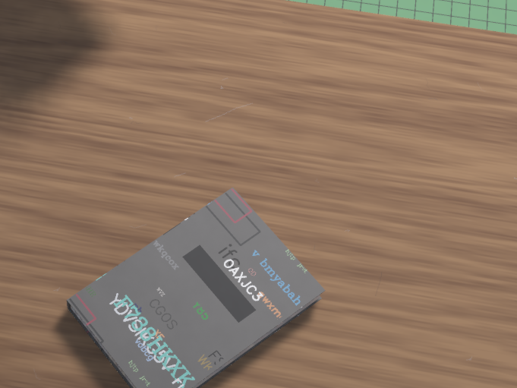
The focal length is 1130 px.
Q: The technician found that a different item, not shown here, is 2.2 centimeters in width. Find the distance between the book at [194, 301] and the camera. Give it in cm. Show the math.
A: True size ≈ 12.4 cm
Opposite edges: (153, 240), (239, 358)
Apparent size = sqrt((239 - 153)^2 + (358 - 240)^2) = 146 px
Distance = focal length * true size / apparent size = 1130 * 12.4 / 146 = 96.0 cm
